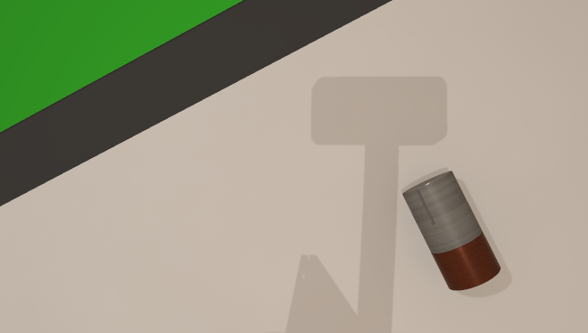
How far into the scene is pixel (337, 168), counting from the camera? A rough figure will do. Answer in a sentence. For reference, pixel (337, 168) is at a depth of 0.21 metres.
The range from the camera to pixel (337, 168) is 0.21 metres.
